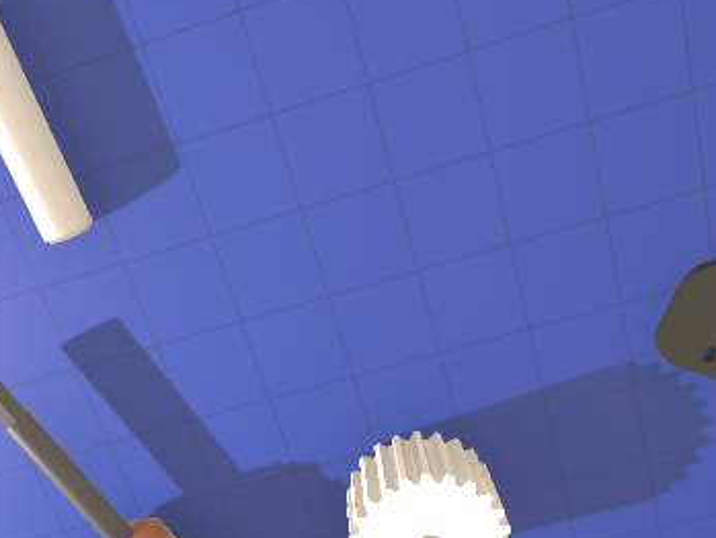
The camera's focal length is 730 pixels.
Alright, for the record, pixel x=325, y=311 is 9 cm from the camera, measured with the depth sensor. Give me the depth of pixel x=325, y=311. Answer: It's 9 cm away.
